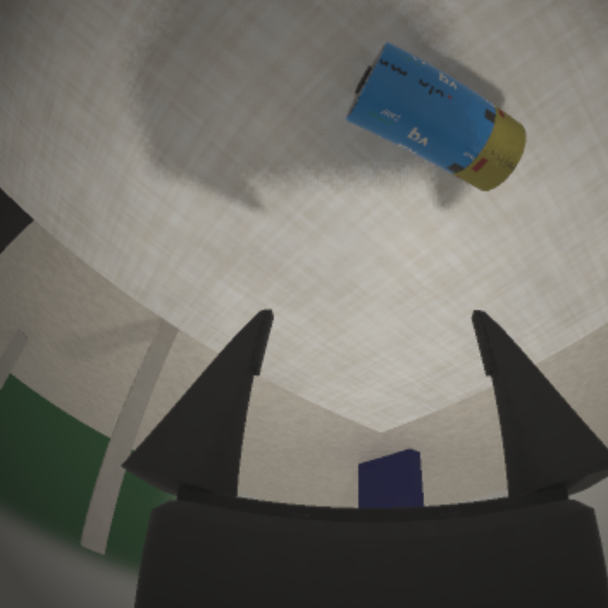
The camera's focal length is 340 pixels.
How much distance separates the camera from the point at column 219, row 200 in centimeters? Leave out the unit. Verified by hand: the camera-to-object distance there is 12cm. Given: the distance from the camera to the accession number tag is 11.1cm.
12
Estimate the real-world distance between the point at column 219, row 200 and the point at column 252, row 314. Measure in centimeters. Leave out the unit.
6
